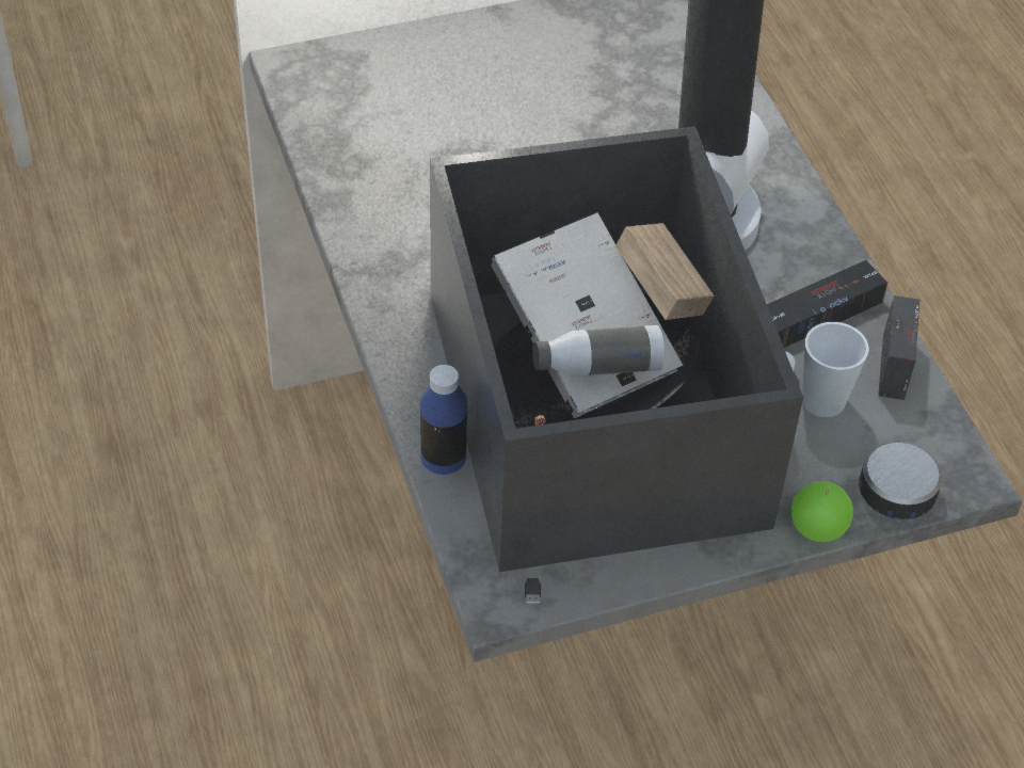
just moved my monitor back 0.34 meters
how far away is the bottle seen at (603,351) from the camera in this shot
2.02 meters
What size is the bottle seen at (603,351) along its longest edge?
0.14 meters
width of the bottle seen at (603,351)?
0.05 meters
